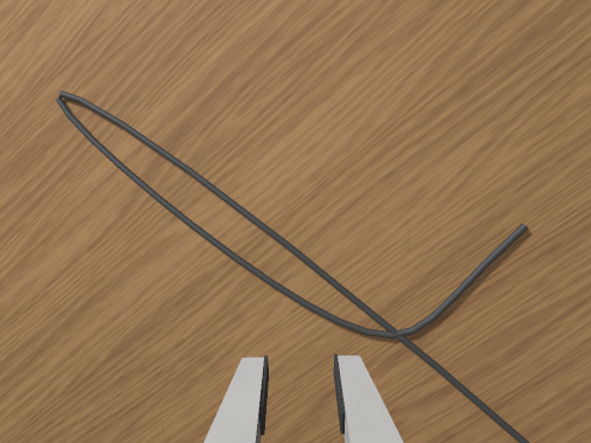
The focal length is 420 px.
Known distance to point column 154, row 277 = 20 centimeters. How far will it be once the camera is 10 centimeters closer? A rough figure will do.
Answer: That would be 10 centimeters.
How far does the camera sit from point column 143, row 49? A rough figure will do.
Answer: That's 19 centimeters.
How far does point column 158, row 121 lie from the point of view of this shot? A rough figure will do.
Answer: The depth is 19 centimeters.
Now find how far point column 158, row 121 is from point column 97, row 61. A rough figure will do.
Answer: I get 4 centimeters.
